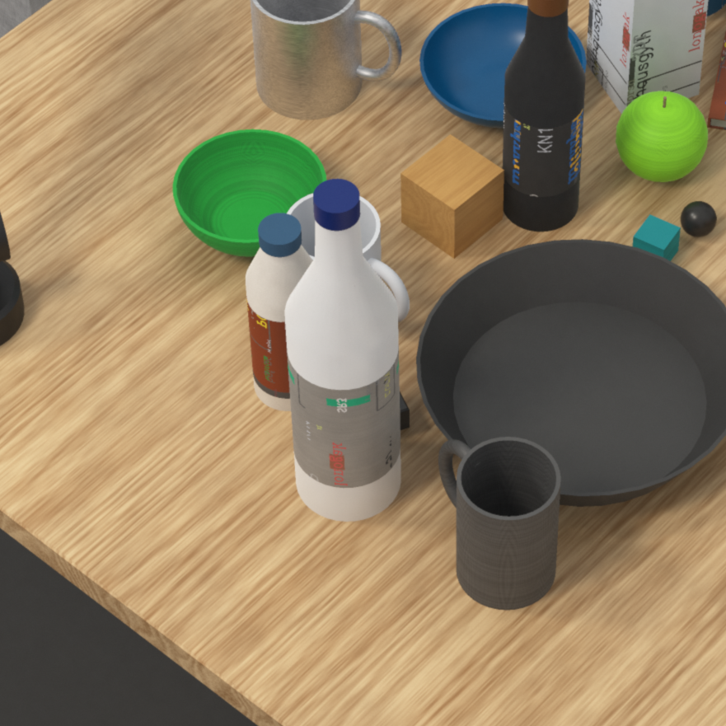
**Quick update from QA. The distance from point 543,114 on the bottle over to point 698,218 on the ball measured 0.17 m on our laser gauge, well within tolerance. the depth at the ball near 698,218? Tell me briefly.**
Depth: 2.29 m.

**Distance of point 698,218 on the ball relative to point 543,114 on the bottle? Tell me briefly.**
The answer is 0.17 m.

